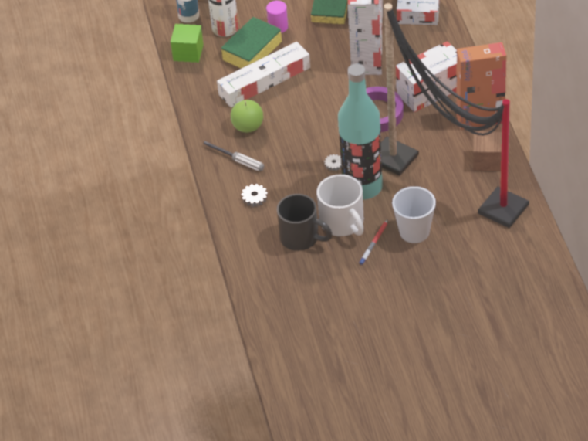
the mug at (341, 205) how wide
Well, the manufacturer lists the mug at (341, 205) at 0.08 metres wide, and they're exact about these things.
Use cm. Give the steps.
Actual size ≈ 8.0 cm (as stated)
So the width is 8.0 cm.
